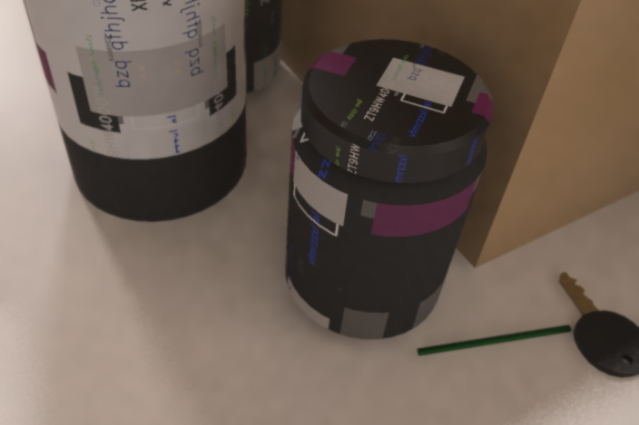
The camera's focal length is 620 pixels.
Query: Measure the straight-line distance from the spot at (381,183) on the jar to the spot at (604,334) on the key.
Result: 13 centimetres
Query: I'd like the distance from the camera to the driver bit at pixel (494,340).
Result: 24.6 centimetres
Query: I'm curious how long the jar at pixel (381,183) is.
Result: 11.3 centimetres
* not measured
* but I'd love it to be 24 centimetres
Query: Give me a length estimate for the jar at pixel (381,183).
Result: 11.3 centimetres
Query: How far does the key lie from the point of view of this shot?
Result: 24.9 centimetres
